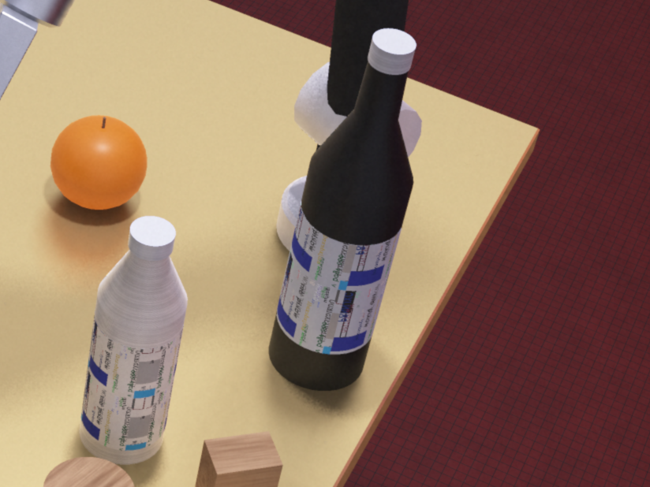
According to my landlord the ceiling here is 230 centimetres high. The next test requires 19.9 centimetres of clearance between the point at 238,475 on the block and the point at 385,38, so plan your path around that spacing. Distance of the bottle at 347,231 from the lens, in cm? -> 125.1 centimetres.
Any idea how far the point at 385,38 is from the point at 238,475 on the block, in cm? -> 31.6 centimetres.
